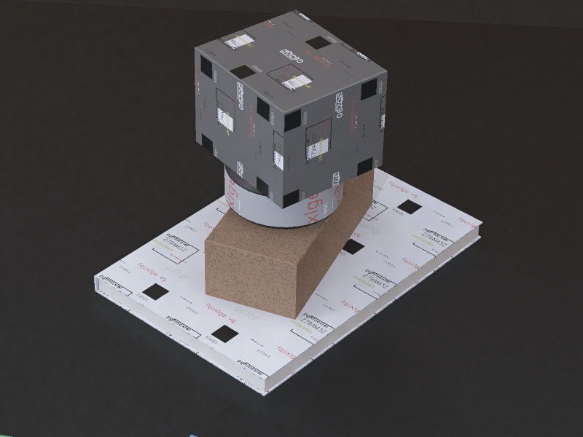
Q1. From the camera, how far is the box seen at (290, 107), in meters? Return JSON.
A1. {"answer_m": 1.21}

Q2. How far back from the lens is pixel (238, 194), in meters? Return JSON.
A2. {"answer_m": 1.29}

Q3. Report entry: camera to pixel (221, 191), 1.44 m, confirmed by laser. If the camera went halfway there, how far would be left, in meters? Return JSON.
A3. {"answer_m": 0.72}

